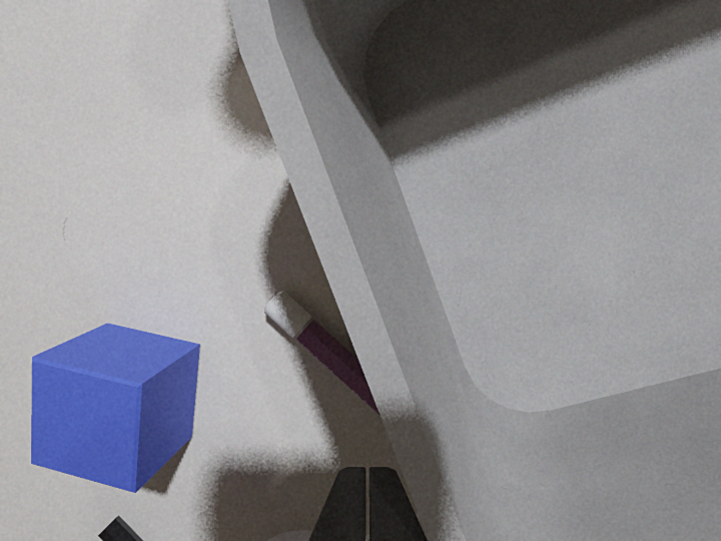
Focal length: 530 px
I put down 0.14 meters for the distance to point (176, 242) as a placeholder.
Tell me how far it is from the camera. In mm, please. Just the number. 184
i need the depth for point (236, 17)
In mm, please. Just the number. 82
